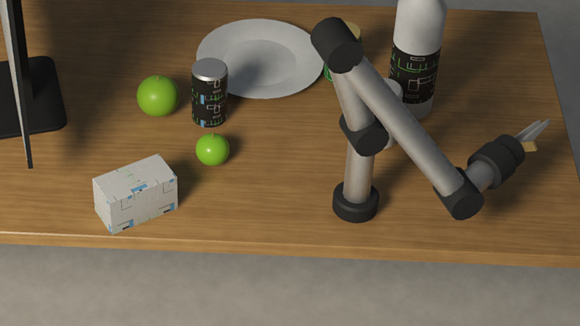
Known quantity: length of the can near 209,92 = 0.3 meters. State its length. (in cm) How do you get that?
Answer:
Physical size = 30.0 cm (as stated)
Answer: 30.0 cm
